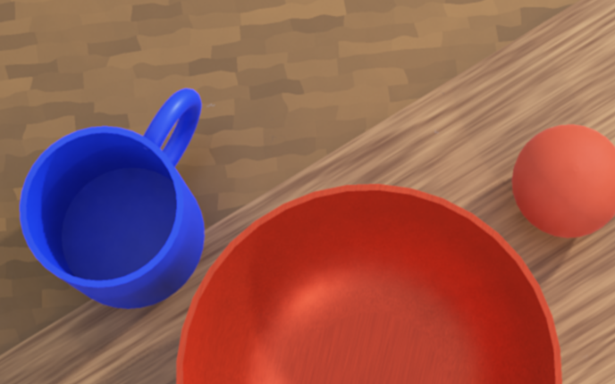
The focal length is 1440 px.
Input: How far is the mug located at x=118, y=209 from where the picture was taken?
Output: I'd estimate 753 millimeters.
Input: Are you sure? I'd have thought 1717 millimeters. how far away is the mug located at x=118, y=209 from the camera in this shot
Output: Looks like 753 millimeters.
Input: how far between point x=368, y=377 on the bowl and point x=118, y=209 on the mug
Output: It's about 156 millimeters.
